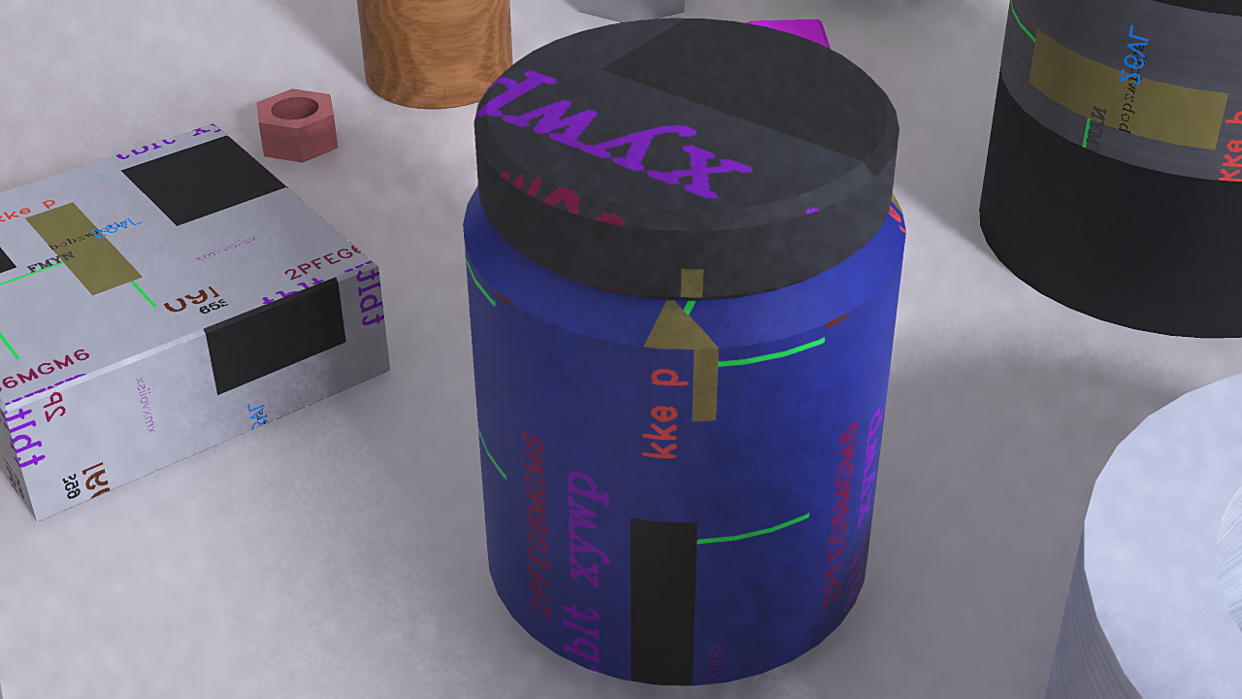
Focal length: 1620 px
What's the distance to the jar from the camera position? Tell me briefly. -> The distance from the camera to the jar is 229 millimeters.
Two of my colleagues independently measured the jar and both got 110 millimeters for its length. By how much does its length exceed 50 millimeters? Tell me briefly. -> That would be 60 millimeters.
